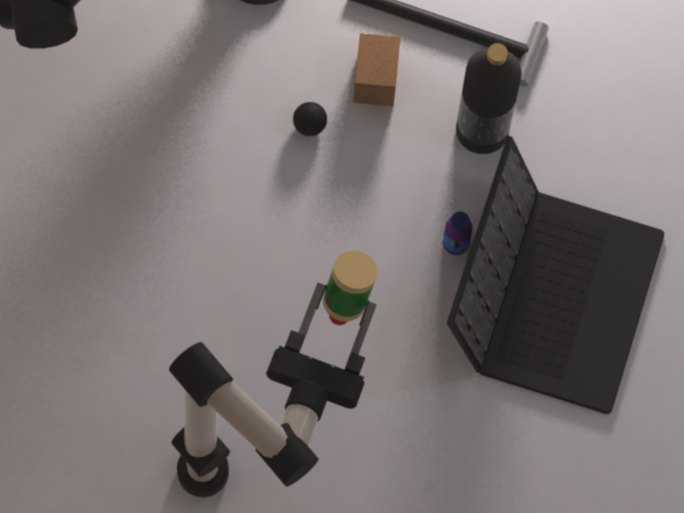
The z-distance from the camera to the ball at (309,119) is 4.25 m.
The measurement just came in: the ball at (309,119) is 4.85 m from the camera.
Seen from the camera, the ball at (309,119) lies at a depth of 4.85 m.
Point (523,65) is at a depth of 4.93 m.
